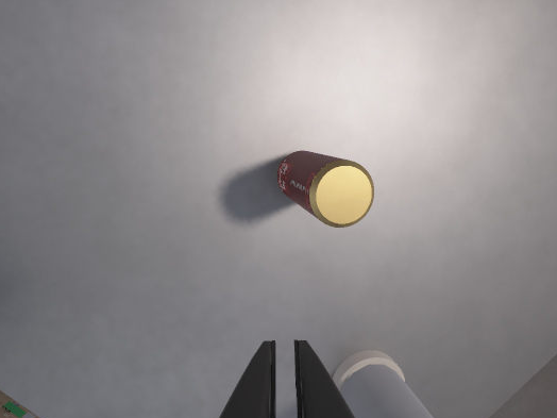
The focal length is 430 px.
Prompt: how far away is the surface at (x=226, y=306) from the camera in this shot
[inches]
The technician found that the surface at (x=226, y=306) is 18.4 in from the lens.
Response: 18.4 in

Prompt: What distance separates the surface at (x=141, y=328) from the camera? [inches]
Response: 17.8 in

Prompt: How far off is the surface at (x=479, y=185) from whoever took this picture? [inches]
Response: 19.8 in

